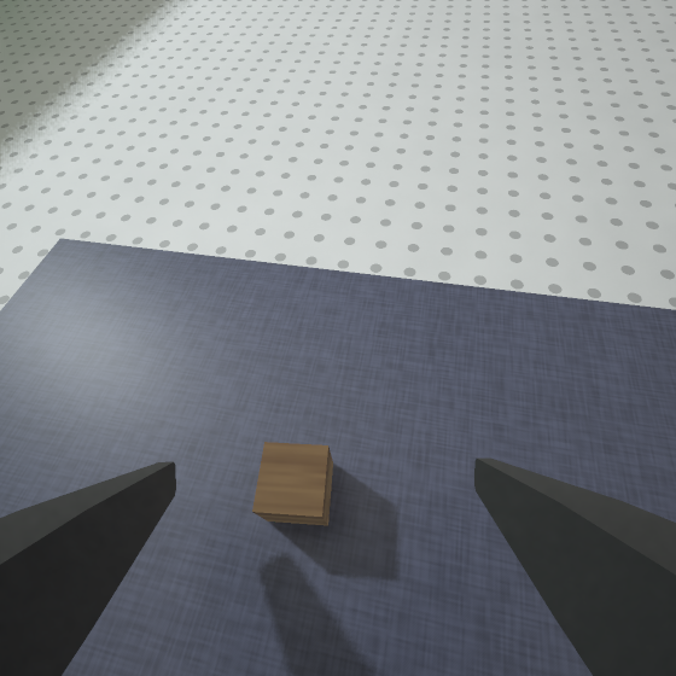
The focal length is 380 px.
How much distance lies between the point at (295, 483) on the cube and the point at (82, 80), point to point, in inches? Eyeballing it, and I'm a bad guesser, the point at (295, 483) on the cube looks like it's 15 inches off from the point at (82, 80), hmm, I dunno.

16.3 inches.

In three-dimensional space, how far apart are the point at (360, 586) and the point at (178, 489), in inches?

3 inches.

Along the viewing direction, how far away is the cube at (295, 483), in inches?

4.9 inches.

